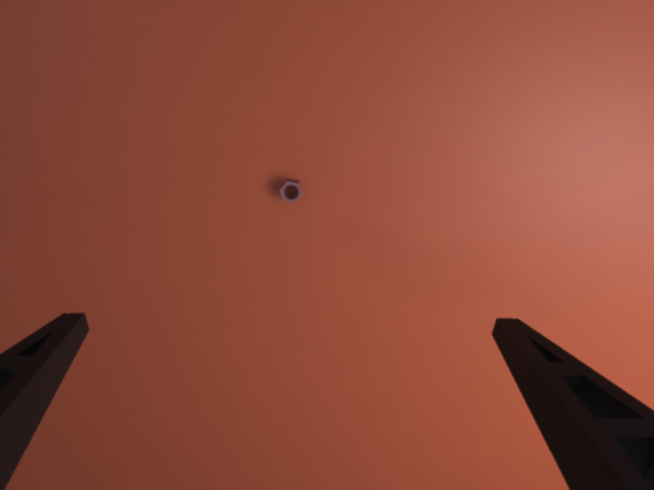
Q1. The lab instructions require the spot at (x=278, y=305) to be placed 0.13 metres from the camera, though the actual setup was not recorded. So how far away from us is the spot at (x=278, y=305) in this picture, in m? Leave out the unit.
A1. 0.23

